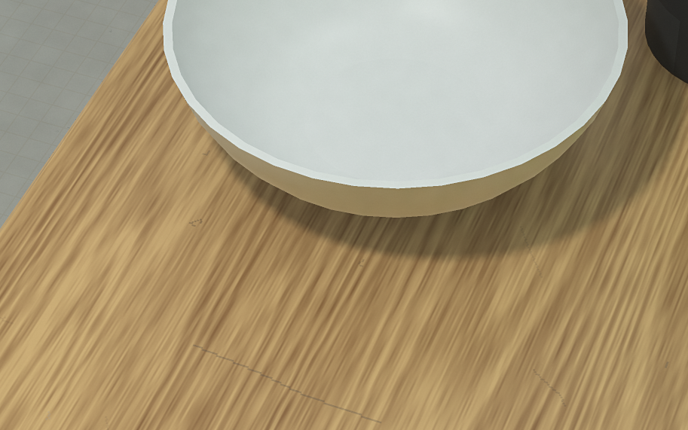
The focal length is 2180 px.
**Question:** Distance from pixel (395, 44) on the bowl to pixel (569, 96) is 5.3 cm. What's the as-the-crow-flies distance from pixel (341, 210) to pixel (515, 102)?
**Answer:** A string stretched from pixel (341, 210) to pixel (515, 102) would measure 6.5 cm.

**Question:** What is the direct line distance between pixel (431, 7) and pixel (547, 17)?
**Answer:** The vector from pixel (431, 7) to pixel (547, 17) has a length of 3.2 cm.

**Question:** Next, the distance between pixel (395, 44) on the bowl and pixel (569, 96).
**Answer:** The vector from pixel (395, 44) on the bowl to pixel (569, 96) has a length of 5.3 cm.

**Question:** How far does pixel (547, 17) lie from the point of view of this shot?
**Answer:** Along the camera's viewing axis, pixel (547, 17) is 53.8 cm out.

